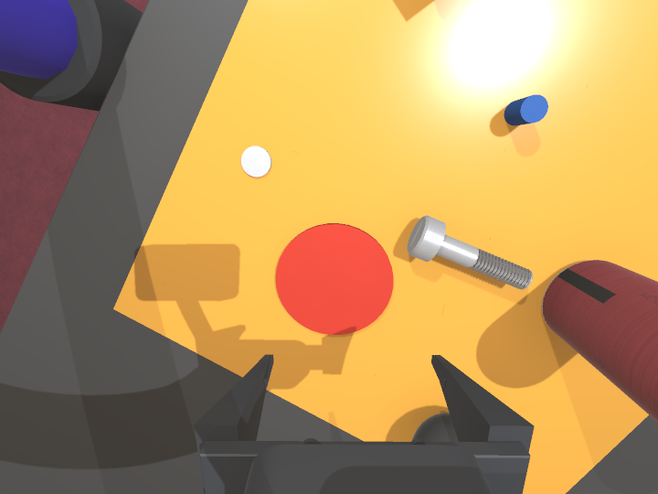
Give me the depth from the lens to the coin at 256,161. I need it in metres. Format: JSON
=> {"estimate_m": 0.248}
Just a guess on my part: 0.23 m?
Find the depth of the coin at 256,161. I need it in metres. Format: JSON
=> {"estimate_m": 0.248}
